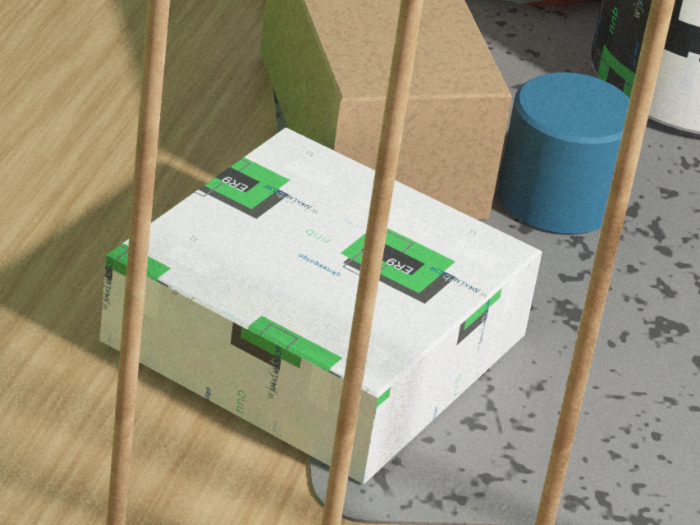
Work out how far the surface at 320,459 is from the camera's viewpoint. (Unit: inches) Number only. 24.3
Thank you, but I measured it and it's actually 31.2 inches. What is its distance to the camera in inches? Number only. 31.2
